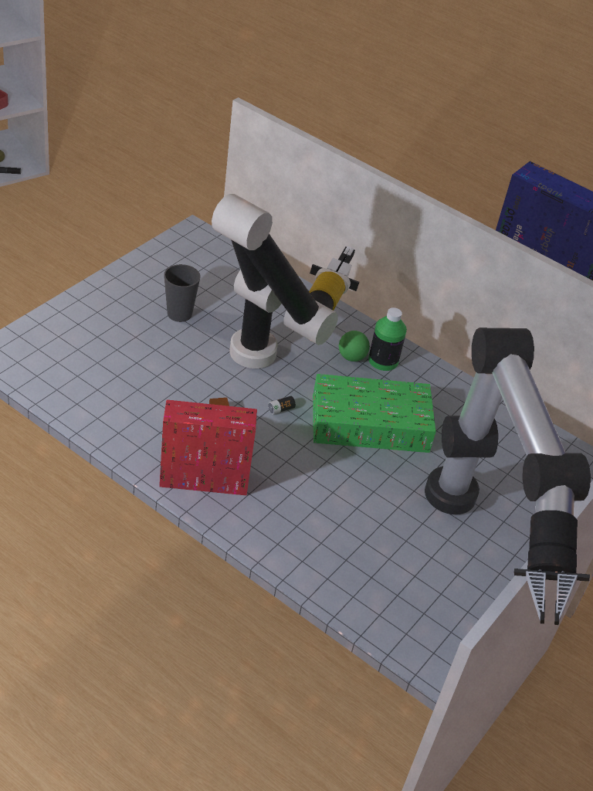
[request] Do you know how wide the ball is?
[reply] Approximately 0.06 meters
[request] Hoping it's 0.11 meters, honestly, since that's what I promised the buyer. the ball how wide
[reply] Approximately 0.06 meters
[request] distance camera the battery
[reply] Approximately 2.28 meters
